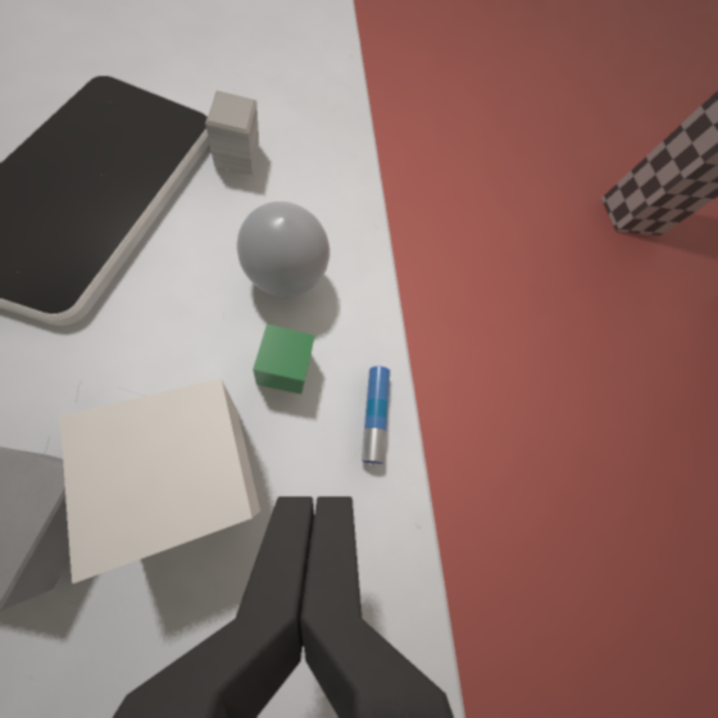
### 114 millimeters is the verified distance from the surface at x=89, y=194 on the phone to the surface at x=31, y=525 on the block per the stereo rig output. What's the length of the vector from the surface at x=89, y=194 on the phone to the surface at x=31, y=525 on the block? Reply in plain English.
From what you told me, 114 millimeters.

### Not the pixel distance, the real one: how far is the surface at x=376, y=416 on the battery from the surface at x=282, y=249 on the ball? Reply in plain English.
I get 63 millimeters.

